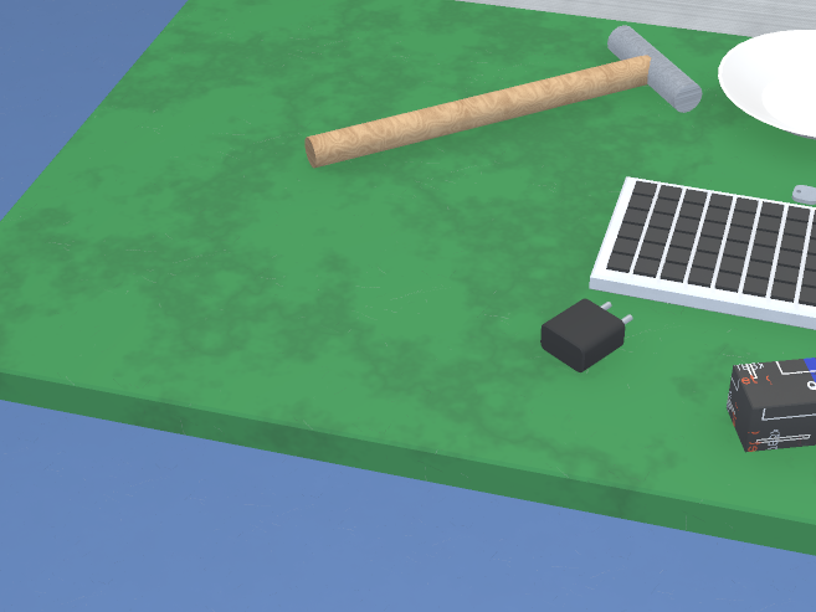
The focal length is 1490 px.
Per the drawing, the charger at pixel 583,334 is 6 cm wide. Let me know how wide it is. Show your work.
Actual span ≈ 6.0 cm (given)
No estimate is needed, so the answer is 6.0 cm.
